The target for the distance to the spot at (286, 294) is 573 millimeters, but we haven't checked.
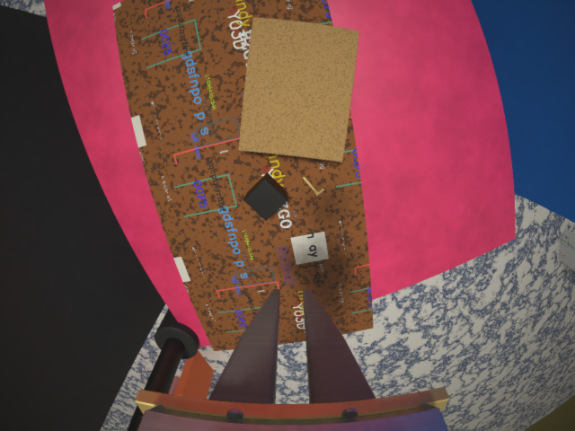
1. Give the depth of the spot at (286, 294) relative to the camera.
about 477 millimeters
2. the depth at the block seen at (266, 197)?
about 377 millimeters
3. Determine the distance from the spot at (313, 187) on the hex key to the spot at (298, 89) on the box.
about 139 millimeters
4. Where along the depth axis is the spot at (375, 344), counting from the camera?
about 1479 millimeters
